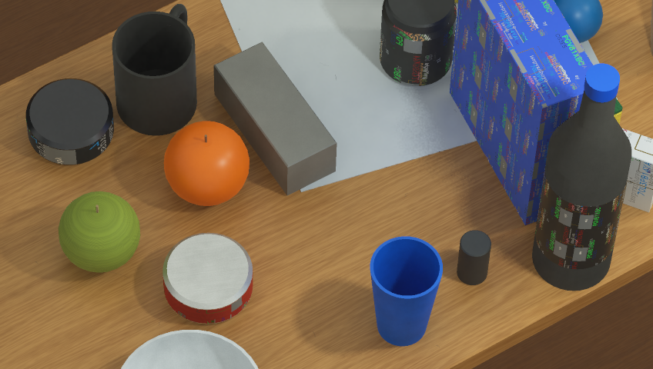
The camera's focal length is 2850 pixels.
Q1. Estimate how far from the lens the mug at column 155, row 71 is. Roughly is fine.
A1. Its depth is about 9 feet.

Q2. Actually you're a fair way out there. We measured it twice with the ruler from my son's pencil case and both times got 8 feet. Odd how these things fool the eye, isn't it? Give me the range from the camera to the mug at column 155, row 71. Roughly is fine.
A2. It's 8 feet away.

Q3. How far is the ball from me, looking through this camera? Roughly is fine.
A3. It's 8 feet away.

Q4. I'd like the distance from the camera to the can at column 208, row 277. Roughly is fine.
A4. Depth: 8 feet.

